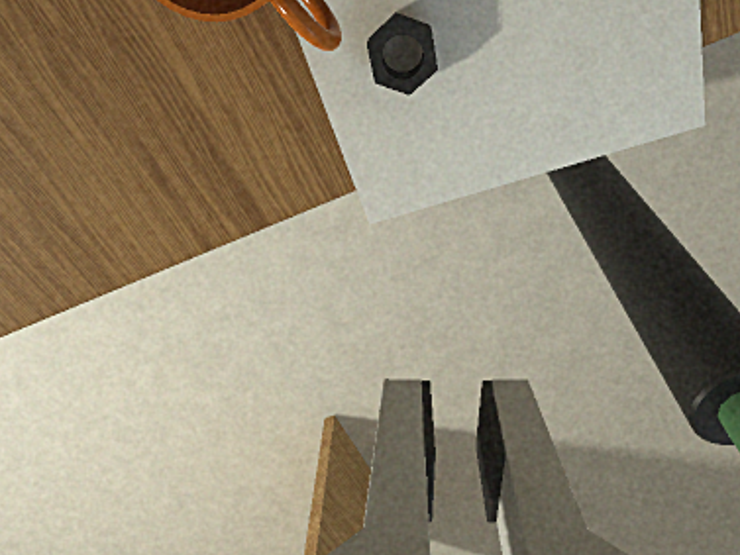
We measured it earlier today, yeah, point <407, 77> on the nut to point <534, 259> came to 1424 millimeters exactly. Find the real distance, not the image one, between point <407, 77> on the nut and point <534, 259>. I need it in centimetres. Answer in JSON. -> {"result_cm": 142.4}
